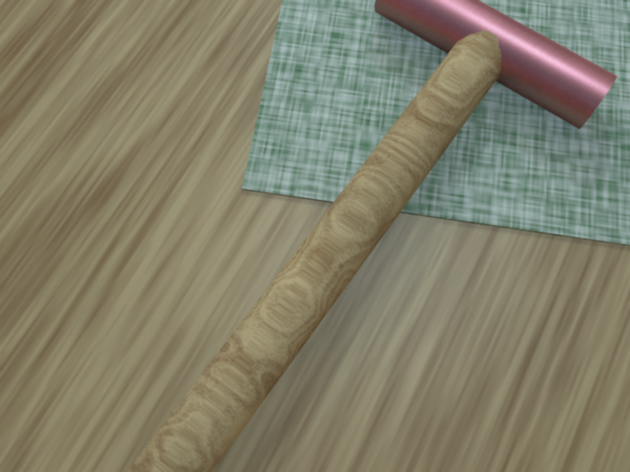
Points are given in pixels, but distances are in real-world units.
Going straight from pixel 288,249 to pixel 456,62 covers 10.9 cm.
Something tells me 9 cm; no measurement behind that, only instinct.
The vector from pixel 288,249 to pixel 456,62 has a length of 10.9 cm.
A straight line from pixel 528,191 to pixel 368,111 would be 8.1 cm long.
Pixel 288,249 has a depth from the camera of 26.6 cm.
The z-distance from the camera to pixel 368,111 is 28.7 cm.
